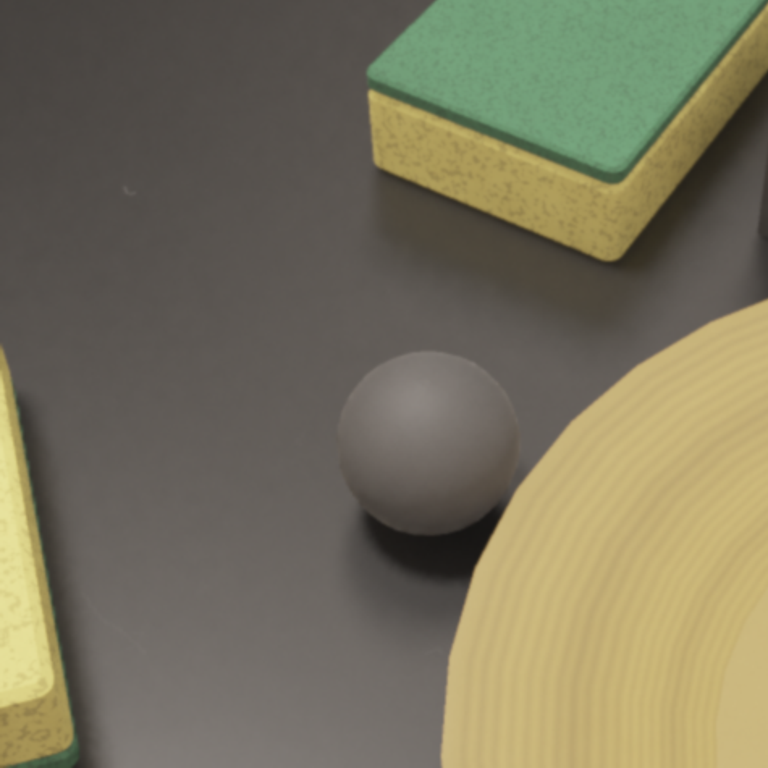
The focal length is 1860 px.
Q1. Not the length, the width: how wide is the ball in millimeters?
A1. Roughly 38 mm

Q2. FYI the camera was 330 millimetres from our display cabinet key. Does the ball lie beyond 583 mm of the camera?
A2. No

